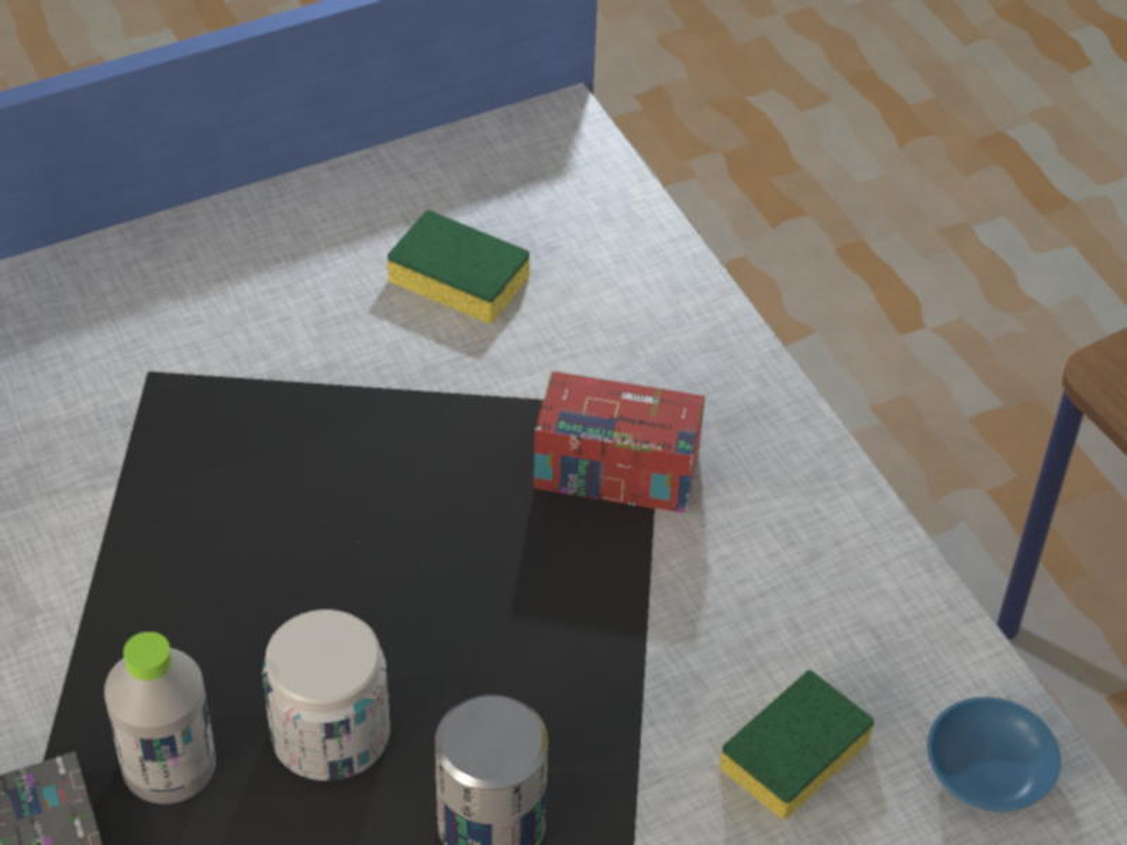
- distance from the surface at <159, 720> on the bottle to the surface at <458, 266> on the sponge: 0.53 meters
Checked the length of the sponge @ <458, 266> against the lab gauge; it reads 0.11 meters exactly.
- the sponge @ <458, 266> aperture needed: 0.07 meters
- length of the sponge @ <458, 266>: 0.11 meters
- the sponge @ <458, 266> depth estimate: 1.88 meters
